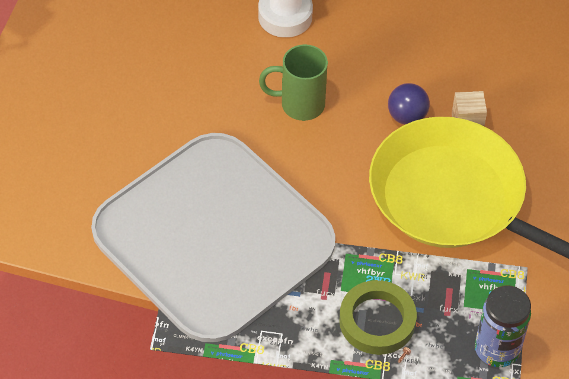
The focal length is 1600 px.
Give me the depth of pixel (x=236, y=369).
3.07 meters
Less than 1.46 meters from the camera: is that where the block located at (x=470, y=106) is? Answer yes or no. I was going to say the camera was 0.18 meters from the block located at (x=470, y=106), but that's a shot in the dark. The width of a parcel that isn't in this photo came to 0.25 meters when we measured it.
no
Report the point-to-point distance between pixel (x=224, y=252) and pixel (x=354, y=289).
0.21 meters
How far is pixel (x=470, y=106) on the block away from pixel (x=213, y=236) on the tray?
0.46 meters
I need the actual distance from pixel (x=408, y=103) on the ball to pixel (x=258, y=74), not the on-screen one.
0.26 meters
